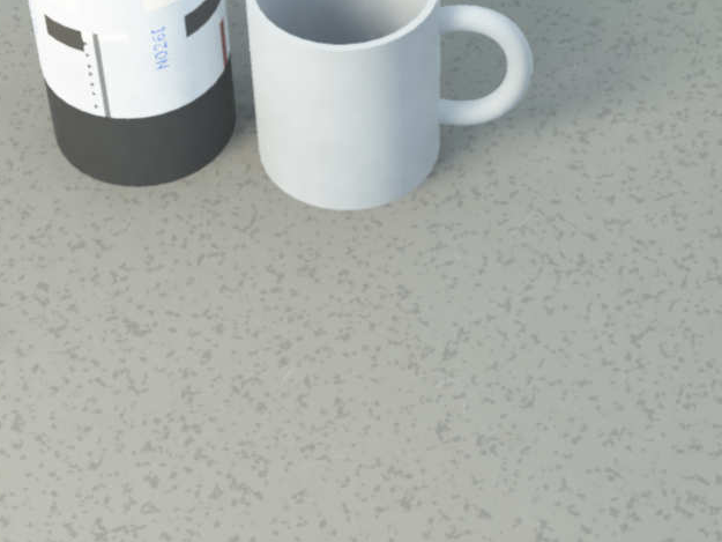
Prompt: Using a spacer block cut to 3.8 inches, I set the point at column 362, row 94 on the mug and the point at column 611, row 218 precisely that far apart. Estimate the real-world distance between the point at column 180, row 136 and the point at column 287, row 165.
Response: 1.4 inches.

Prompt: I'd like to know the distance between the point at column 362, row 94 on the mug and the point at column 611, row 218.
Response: 3.8 inches.

